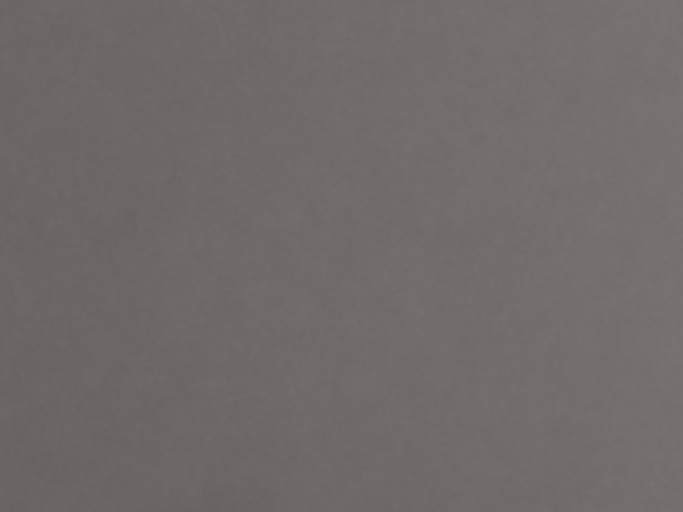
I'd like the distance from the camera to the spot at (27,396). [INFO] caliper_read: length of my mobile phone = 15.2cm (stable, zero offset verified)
10.3cm
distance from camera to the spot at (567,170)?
10.9cm
